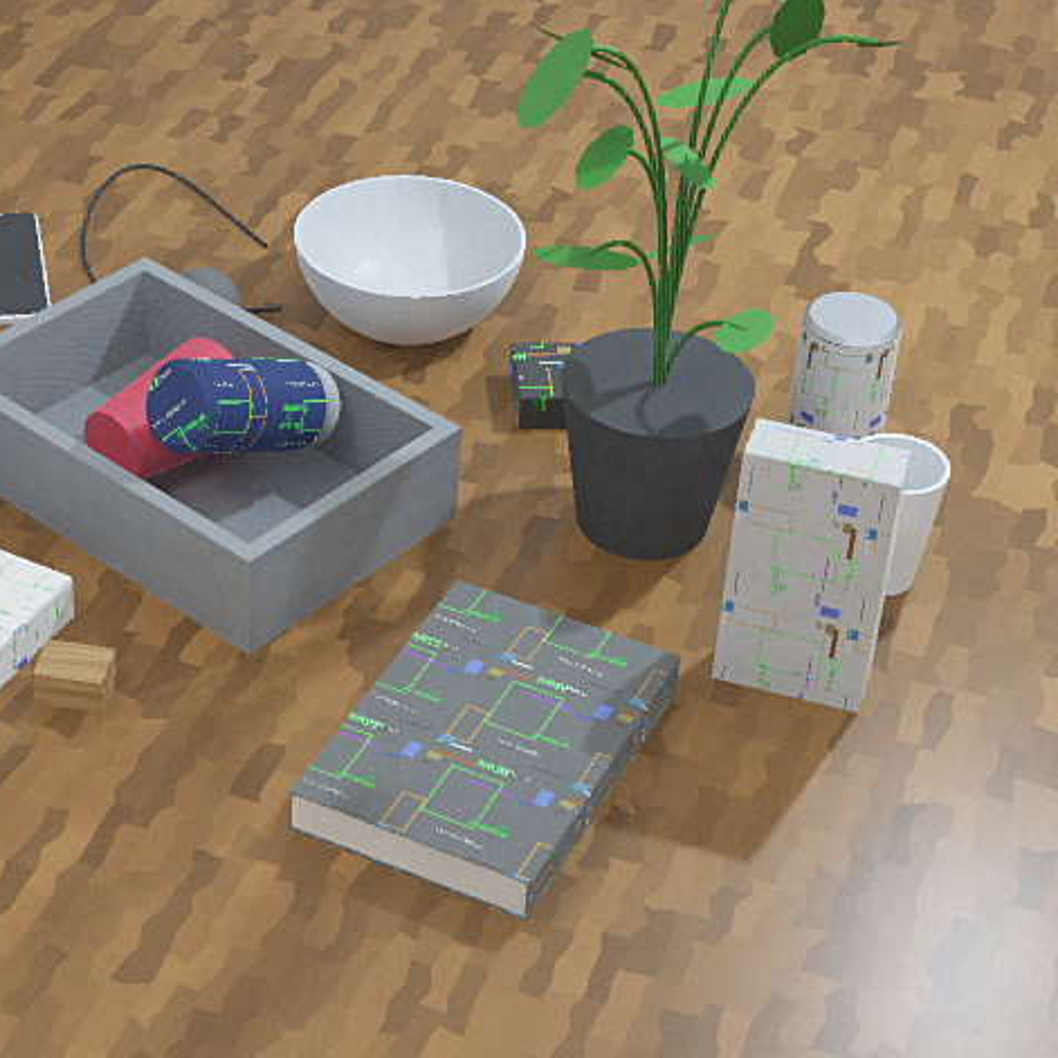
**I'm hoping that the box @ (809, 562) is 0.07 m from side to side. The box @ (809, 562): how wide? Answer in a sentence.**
The box @ (809, 562) measures 0.09 m across.

